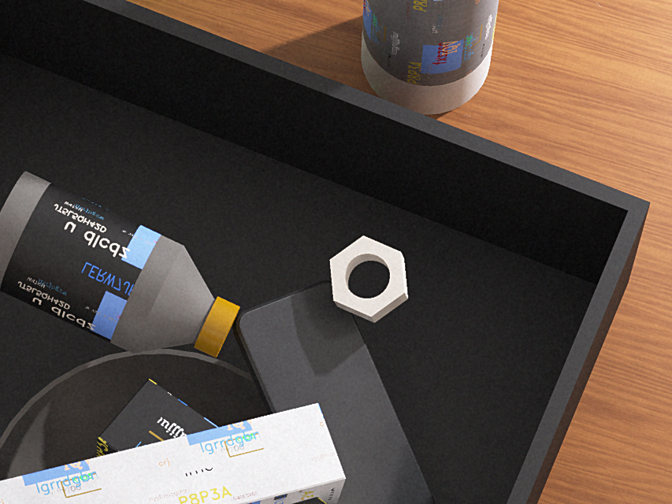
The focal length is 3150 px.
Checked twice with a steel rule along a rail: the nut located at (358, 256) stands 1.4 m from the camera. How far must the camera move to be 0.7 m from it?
0.7 m
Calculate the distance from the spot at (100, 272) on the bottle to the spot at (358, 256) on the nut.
0.12 m
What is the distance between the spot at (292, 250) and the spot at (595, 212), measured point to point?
0.16 m
